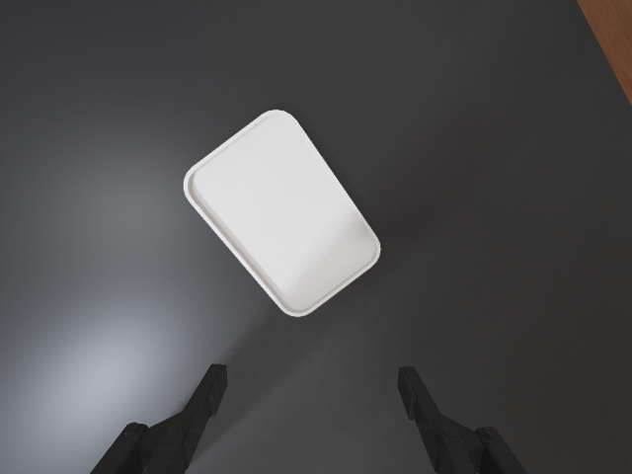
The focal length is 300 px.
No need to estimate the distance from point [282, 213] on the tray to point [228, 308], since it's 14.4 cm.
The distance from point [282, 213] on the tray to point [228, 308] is 14.4 cm.
